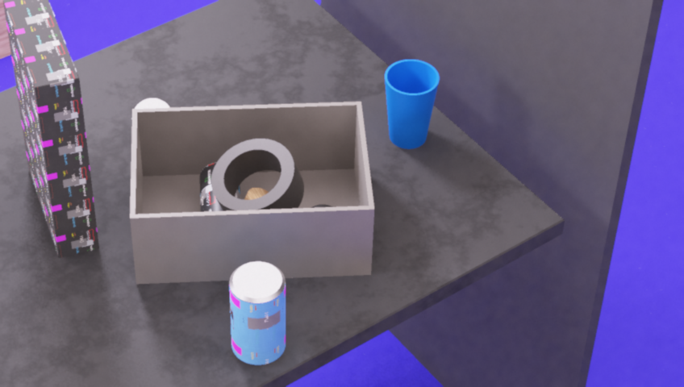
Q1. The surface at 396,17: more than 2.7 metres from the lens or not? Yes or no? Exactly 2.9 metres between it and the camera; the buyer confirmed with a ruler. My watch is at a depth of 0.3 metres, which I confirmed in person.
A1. Yes

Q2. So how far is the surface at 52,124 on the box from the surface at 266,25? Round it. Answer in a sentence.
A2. The distance from the surface at 52,124 on the box to the surface at 266,25 is 0.7 metres.

